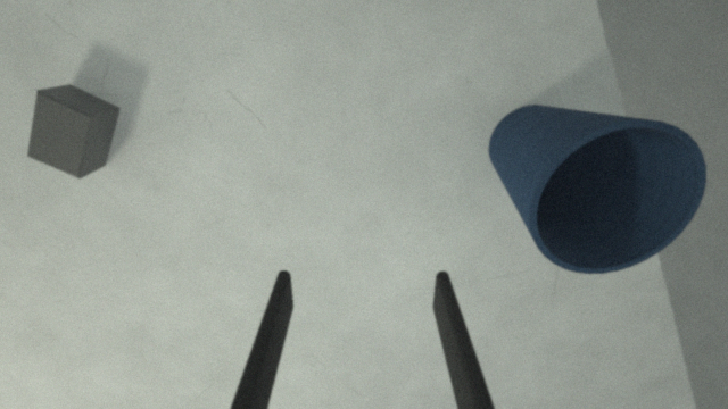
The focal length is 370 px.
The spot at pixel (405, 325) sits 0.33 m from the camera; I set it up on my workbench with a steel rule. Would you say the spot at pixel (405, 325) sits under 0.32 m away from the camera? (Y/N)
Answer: N
